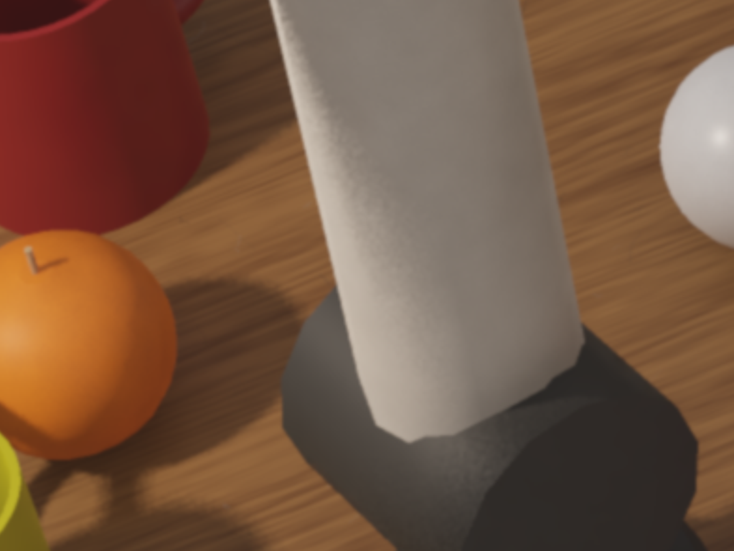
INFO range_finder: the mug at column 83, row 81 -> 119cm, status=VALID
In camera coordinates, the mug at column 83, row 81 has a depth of 119cm.
